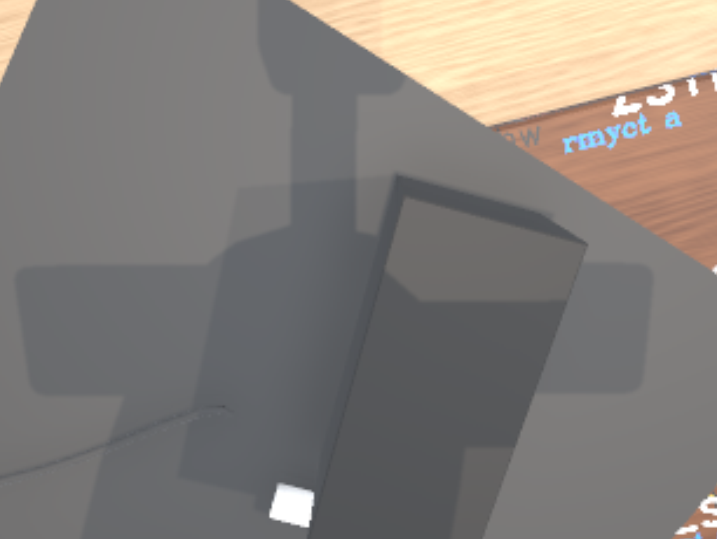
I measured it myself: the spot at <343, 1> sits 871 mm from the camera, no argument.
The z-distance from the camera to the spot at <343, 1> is 871 mm.
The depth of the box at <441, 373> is 246 mm.
